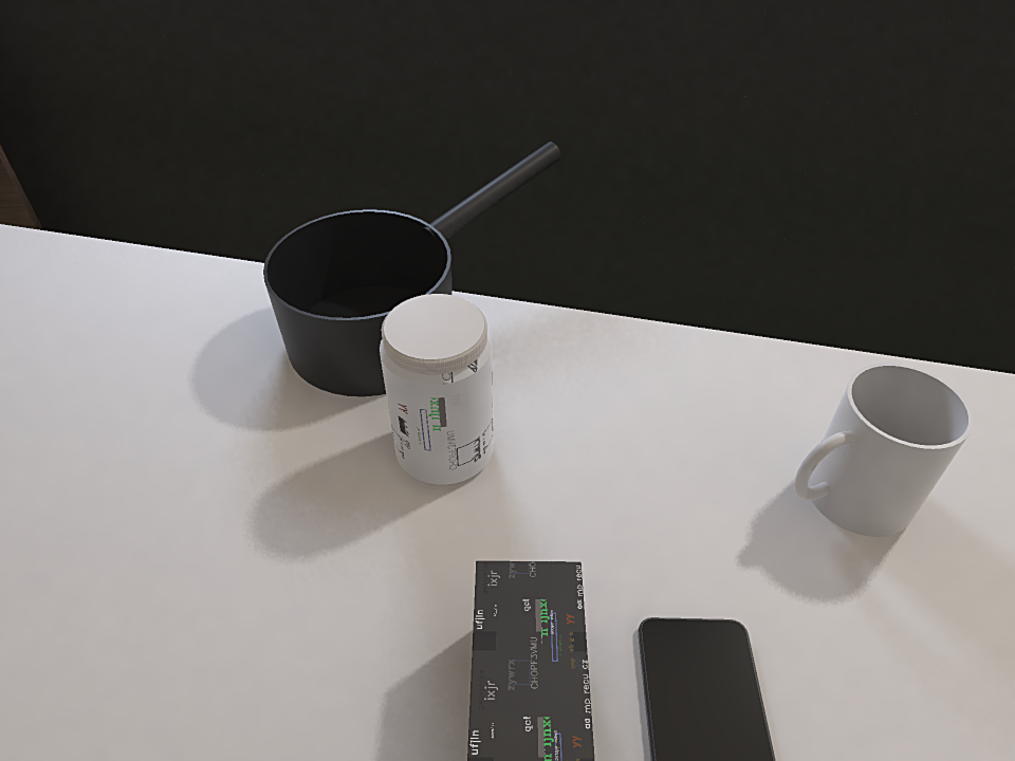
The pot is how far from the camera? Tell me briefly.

I'd say 800 millimetres.

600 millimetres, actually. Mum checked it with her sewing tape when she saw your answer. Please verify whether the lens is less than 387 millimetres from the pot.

no

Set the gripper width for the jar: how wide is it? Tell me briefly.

60 millimetres wide.

